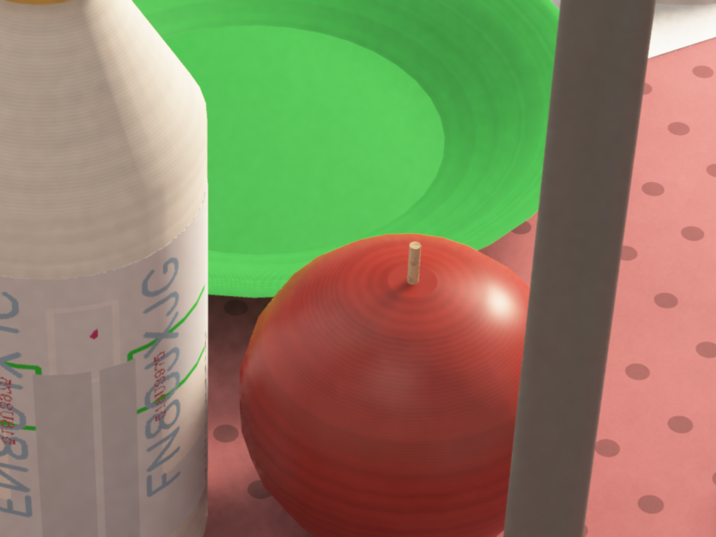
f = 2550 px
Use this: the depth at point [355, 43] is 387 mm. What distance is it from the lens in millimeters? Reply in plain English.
In camera coordinates, point [355, 43] has a depth of 387 mm.
